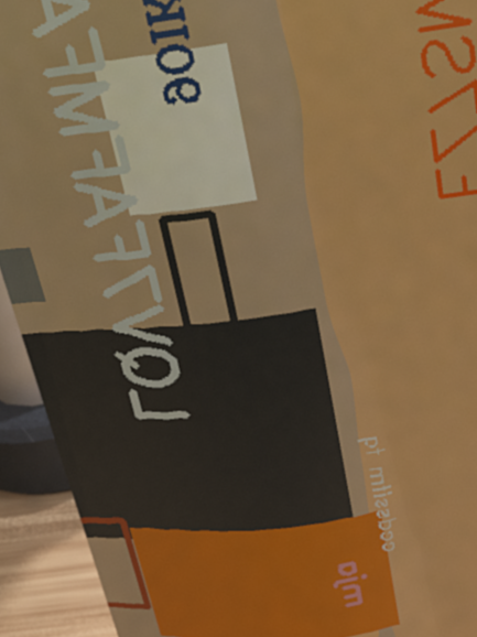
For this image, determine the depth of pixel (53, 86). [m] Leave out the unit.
0.25

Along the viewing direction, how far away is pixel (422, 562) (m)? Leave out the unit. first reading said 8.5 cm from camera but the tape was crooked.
0.302

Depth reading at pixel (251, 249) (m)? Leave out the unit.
0.262

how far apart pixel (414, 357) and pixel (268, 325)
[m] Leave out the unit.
0.031

